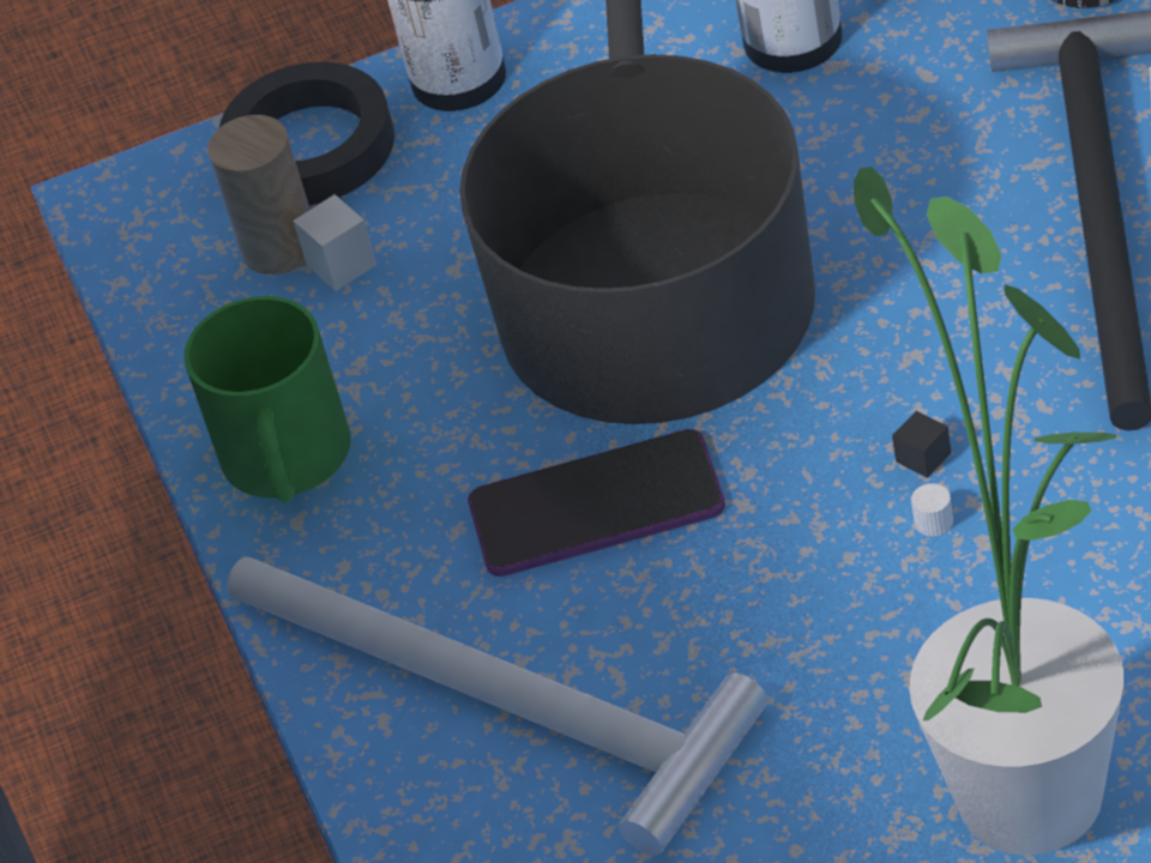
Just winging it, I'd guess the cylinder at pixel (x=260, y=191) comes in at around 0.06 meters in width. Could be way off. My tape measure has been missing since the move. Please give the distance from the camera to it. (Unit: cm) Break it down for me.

Physical size: about 4.9 cm
Edges: (225, 207), (302, 182)
Size in pixels = sqrt((302 - 225)^2 + (207 - 182)^2) = 81 px
Focal length: about 3690 px
Depth = focal length * physical size / size in pixels = 3690 * 4.9 / 81 = 223.2 cm
